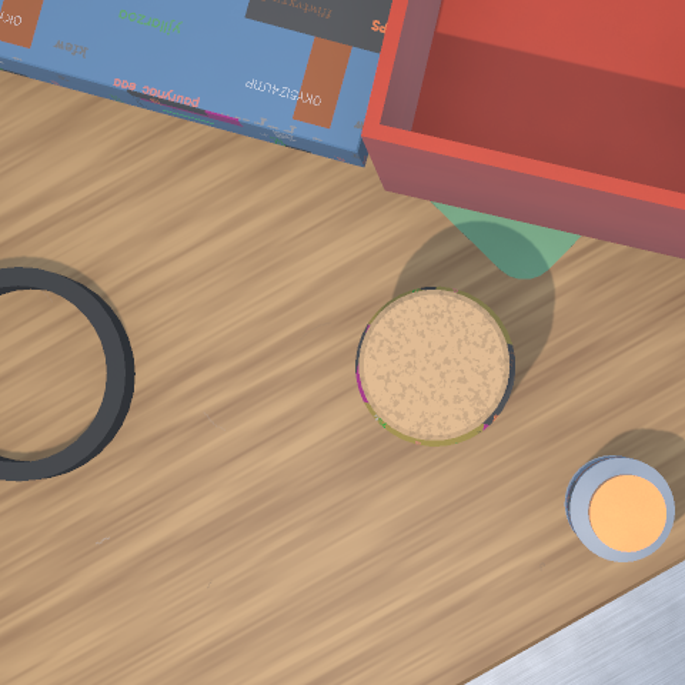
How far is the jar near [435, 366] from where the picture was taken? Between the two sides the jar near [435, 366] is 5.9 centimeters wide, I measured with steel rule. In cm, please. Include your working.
Physical size = 5.9 cm (given)
Opposite edges: (356, 366), (514, 366)
Apparent size = 514 − 356 = 158 px
Focal length ≈ 2000 px
Depth = focal length × physical size ÷ apparent size = 2000 × 5.9 ÷ 158 = 74.7 cm
